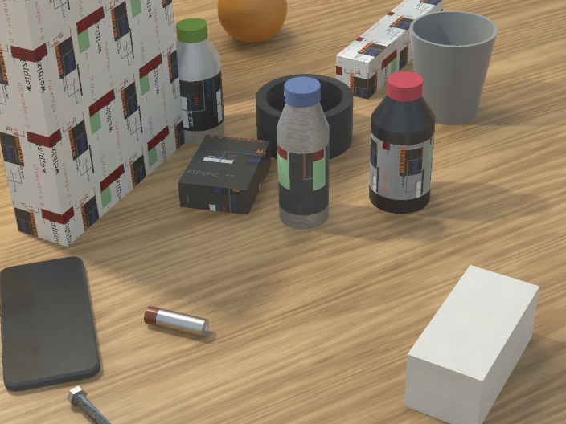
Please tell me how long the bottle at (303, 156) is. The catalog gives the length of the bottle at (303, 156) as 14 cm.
14 cm.
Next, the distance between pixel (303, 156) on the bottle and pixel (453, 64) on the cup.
About 22.9 cm.
